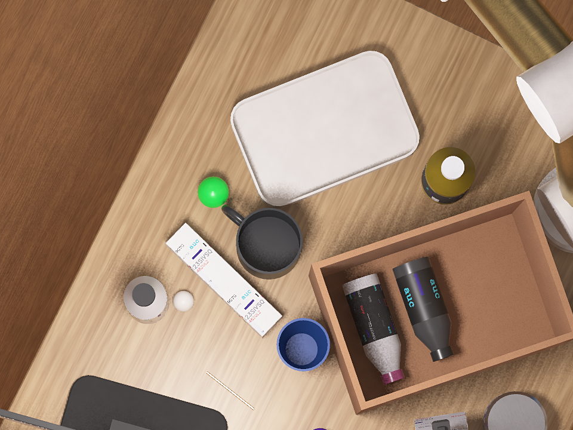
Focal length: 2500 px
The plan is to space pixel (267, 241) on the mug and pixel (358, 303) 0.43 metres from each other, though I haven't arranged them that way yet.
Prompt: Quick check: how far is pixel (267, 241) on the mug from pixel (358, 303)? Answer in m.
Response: 0.16 metres

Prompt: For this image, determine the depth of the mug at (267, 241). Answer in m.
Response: 3.42 metres

